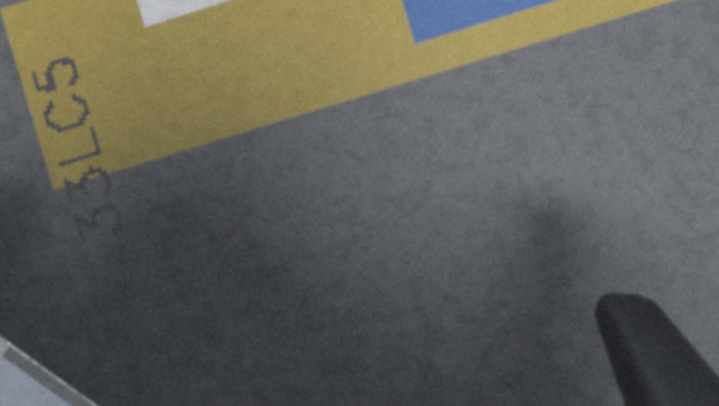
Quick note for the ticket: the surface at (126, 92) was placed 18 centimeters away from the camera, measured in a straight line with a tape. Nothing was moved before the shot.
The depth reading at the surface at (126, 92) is 18 centimeters.
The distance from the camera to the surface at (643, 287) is 18.1 centimeters.
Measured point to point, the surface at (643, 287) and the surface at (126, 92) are 11.2 centimeters apart.
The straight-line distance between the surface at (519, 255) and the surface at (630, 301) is 3.7 centimeters.
